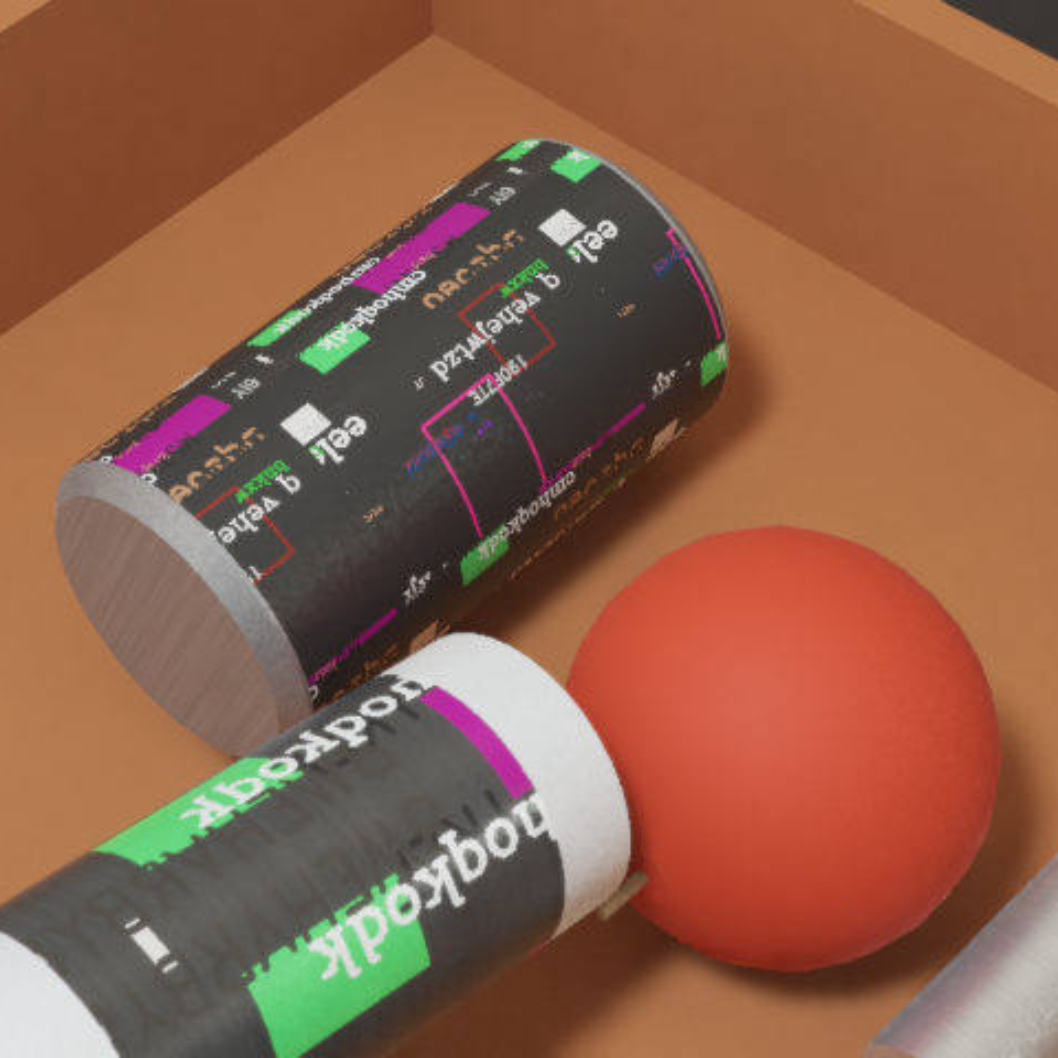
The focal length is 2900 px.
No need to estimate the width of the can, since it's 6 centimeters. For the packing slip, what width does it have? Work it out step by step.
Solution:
Real size = 6.0 cm (your figure)
No estimate is needed, so the answer is 6.0 cm.
